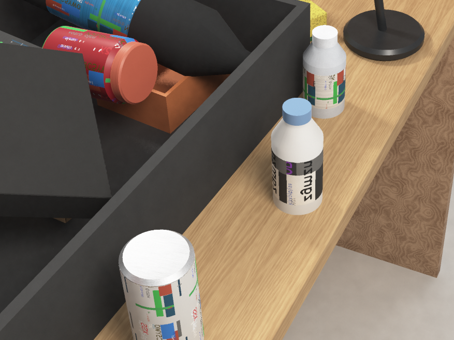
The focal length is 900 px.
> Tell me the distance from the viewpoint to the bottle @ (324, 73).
About 1.063 meters.
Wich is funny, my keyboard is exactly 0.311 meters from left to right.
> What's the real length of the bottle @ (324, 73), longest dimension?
About 0.116 meters.
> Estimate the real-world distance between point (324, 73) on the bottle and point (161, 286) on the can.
About 0.399 meters.
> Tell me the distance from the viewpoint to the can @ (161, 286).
About 0.757 meters.
